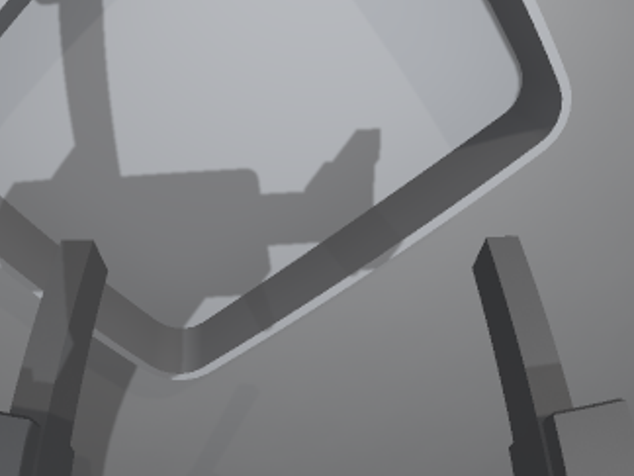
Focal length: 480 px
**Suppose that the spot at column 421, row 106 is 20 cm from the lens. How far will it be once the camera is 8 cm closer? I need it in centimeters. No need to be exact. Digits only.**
12

